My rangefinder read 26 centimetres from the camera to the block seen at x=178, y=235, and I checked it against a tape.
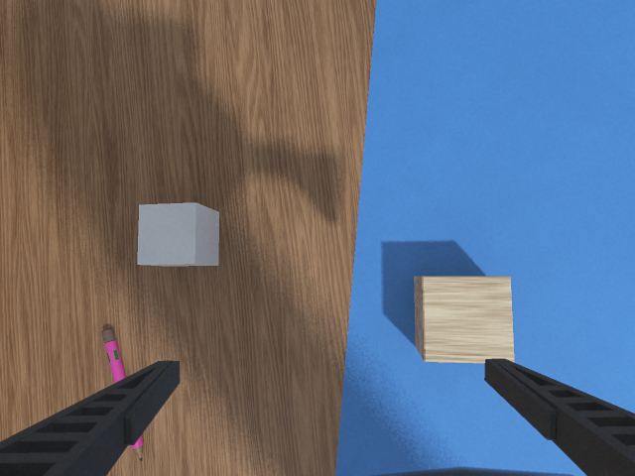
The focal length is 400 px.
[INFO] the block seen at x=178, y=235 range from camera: 26 centimetres
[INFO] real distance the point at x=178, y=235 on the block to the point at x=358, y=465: 20 centimetres
